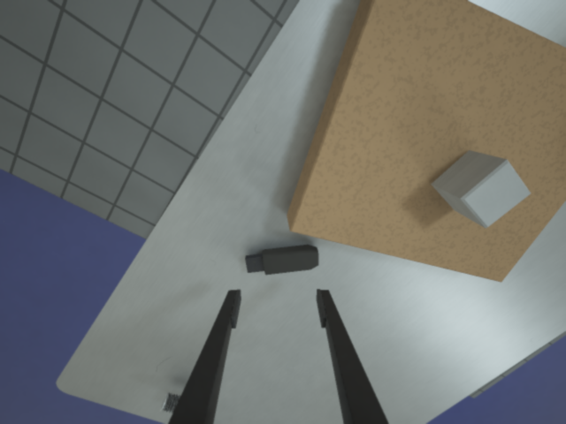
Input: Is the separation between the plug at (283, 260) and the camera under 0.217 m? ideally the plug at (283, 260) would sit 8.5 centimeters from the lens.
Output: yes
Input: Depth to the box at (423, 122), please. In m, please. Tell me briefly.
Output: Approximately 0.126 m.
